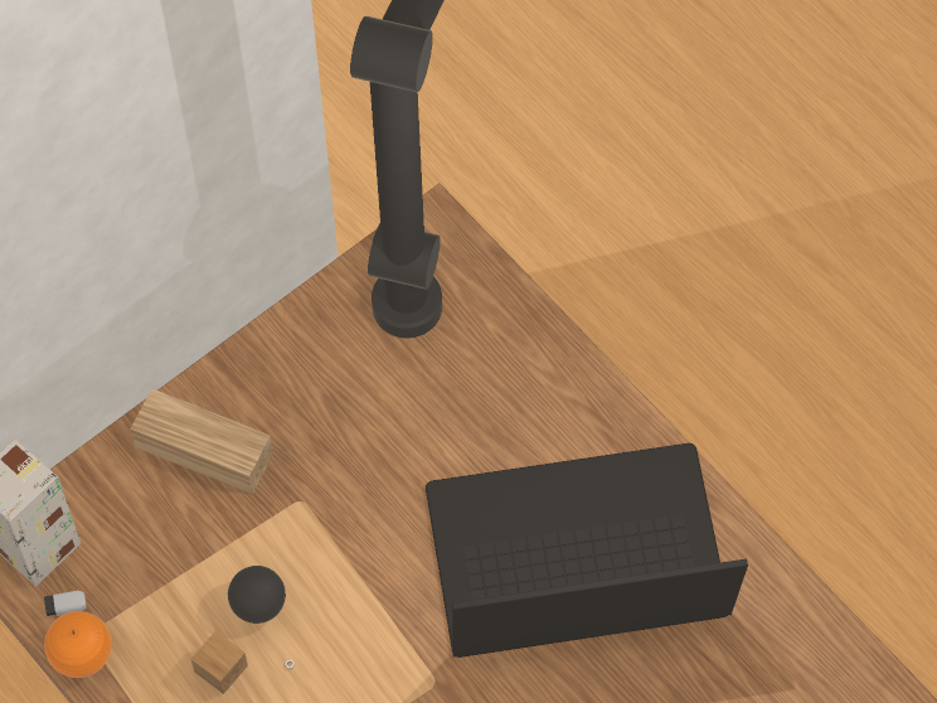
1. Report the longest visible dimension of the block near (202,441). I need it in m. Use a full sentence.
Along its longest axis, the block near (202,441) measures 0.16 metres.
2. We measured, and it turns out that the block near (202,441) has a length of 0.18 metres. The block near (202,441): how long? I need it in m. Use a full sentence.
Along its longest axis, the block near (202,441) measures 0.18 metres.
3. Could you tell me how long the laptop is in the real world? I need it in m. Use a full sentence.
The longest visible dimension of the laptop is 0.35 metres.
